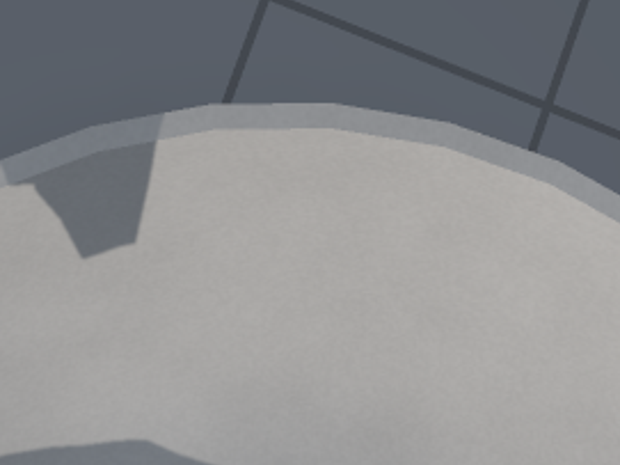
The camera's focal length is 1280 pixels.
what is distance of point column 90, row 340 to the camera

0.175 m

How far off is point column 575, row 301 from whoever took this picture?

0.17 m

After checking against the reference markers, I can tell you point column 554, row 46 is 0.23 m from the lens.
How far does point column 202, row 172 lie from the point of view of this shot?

0.173 m

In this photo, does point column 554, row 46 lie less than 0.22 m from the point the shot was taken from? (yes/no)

No

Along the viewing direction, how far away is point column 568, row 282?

0.184 m

